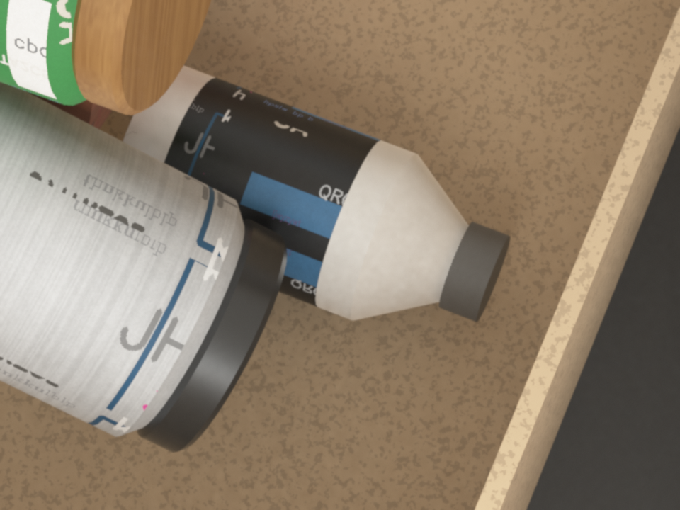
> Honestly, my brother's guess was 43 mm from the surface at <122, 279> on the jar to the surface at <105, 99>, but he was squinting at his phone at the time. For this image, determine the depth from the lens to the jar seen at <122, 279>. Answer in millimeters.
672 mm
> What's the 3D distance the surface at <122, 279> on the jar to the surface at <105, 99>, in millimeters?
58 mm
